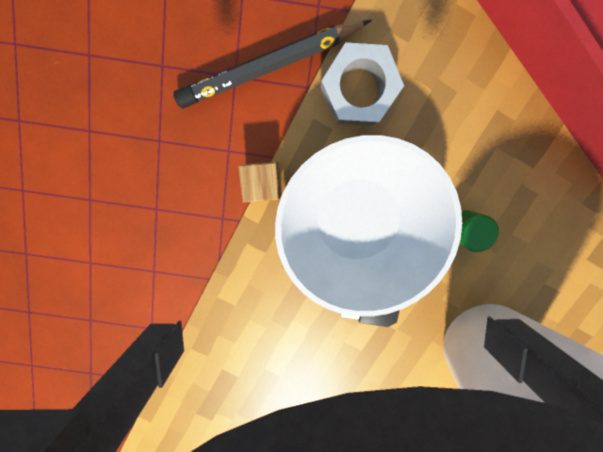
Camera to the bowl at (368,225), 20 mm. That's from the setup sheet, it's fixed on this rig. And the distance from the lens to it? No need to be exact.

Roughly 20 cm. The 20 mm figure must have the wrong number or unit.

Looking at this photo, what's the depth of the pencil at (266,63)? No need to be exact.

18 cm

